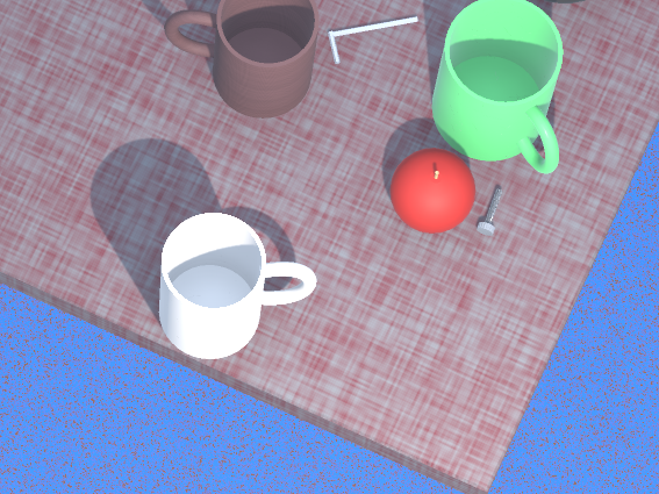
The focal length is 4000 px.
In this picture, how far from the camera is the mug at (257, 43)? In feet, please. 9.4
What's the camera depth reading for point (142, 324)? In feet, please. 9.2
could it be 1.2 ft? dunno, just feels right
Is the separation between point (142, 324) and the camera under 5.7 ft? No
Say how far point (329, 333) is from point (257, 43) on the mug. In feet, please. 0.7
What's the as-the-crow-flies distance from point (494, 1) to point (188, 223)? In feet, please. 0.9
